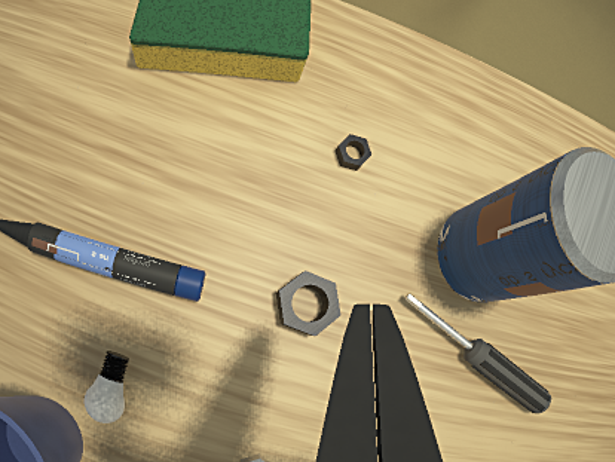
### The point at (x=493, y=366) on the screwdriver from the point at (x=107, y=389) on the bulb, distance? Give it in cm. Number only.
22.5

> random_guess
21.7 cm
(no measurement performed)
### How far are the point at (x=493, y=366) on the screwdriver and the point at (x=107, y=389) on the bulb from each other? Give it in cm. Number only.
22.5

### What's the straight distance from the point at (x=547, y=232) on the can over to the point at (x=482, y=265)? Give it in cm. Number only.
6

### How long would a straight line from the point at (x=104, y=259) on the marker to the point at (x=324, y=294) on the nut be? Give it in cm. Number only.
12.4

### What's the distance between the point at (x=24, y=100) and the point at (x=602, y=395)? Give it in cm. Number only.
47

